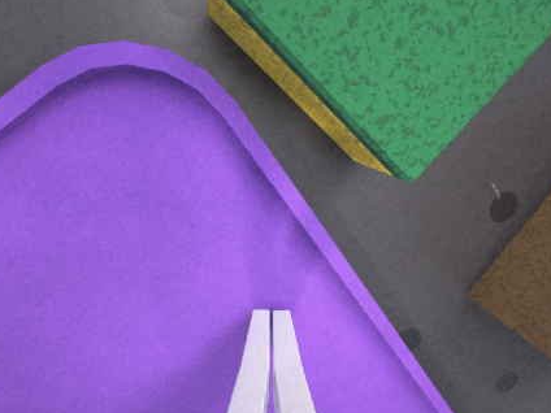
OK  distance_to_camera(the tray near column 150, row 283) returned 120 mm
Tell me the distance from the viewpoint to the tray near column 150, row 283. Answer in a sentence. The depth of the tray near column 150, row 283 is 120 mm.
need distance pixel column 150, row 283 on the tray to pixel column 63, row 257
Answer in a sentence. The 3D distance between pixel column 150, row 283 on the tray and pixel column 63, row 257 comes to 28 mm.
